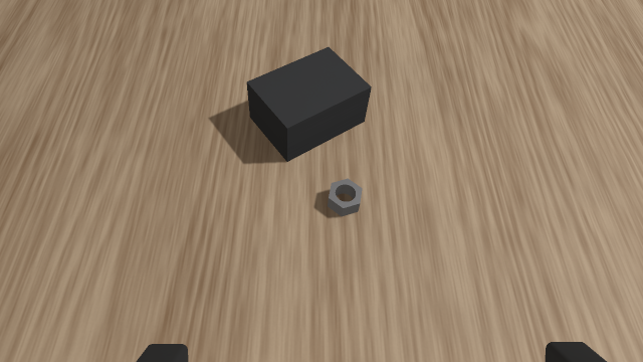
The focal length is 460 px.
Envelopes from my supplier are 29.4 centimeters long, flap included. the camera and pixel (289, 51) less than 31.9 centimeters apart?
yes
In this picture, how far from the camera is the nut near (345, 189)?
about 19.1 centimeters
